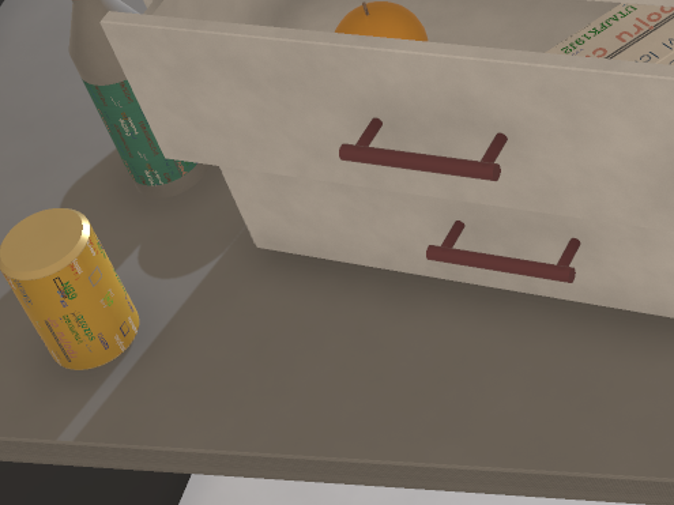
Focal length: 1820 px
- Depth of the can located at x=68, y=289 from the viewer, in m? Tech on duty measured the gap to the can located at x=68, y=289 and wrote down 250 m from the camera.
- I think there's been a mix-up: it looks like 1.35 m, not 250 m.
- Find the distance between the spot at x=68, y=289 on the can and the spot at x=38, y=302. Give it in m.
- 0.03 m
